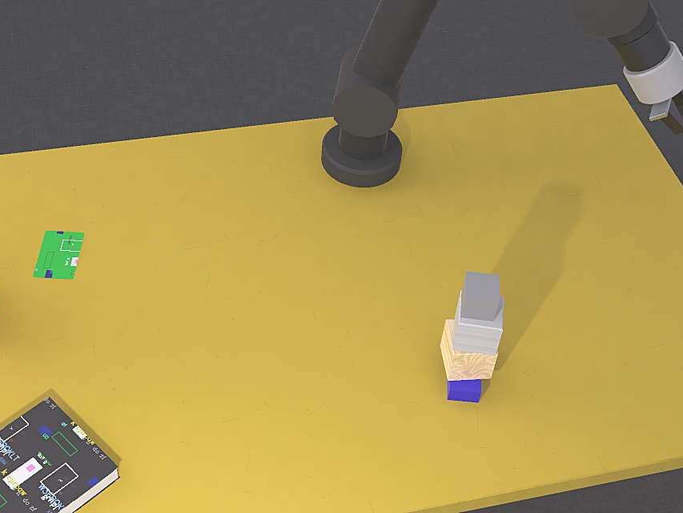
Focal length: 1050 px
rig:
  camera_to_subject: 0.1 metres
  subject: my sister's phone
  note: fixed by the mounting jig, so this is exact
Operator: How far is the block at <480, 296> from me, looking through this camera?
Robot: 1.22 metres
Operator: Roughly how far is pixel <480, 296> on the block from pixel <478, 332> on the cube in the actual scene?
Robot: 0.05 metres
